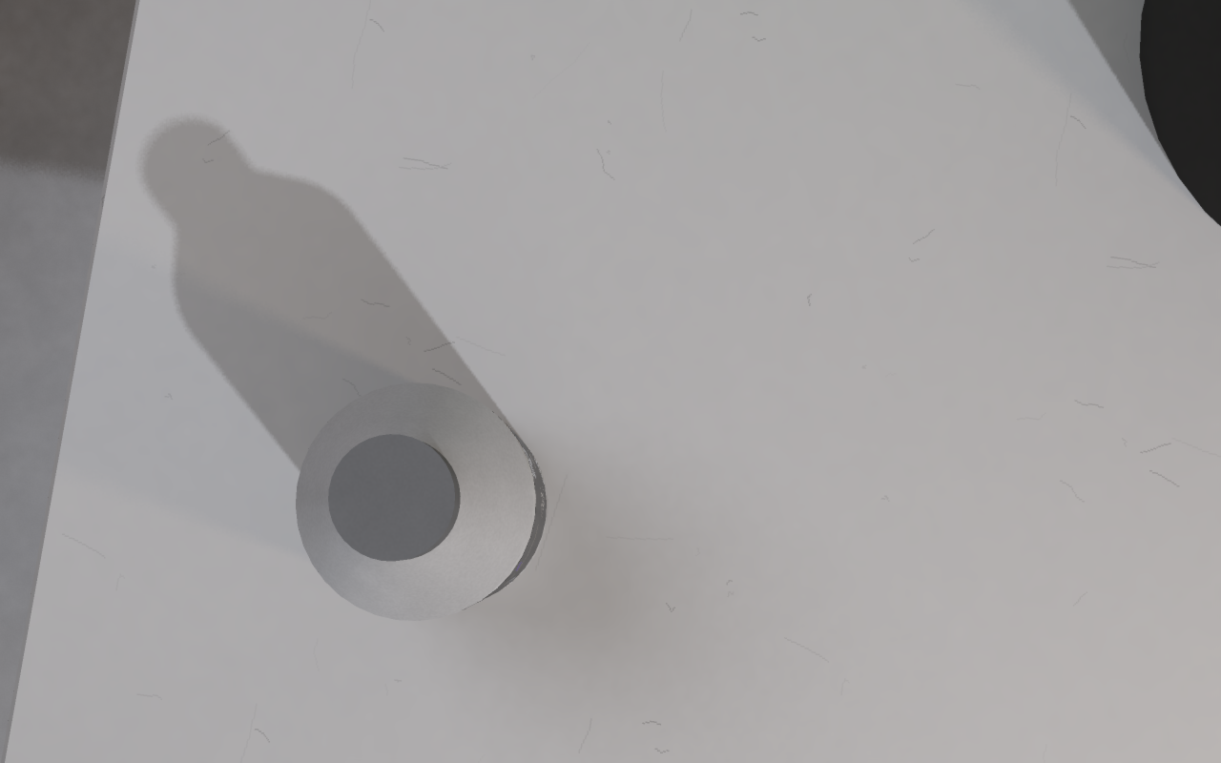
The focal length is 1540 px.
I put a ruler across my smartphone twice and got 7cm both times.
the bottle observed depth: 36cm
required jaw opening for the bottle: 6cm
